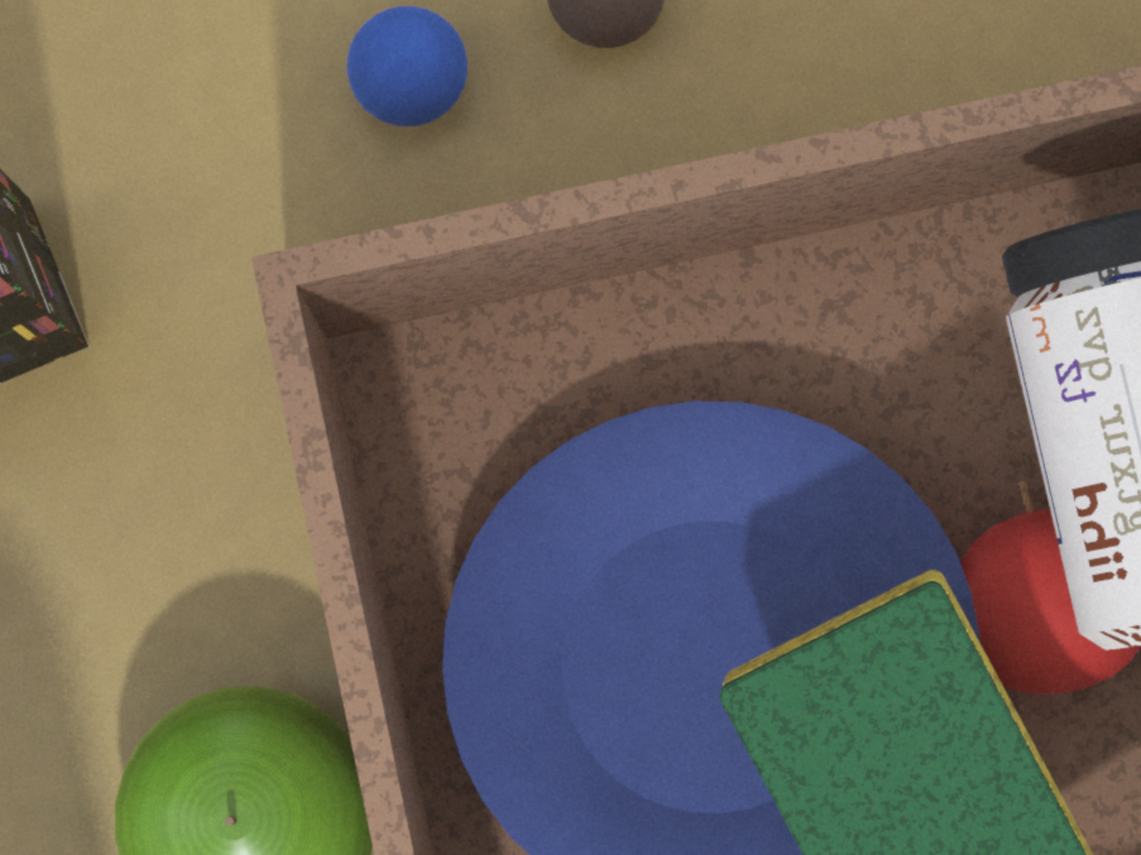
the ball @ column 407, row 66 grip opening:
3.9 centimetres
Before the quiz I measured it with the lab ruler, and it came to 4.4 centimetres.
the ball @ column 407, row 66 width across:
4.4 centimetres
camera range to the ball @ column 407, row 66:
110.1 centimetres
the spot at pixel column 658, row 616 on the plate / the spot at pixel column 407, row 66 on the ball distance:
22.1 centimetres
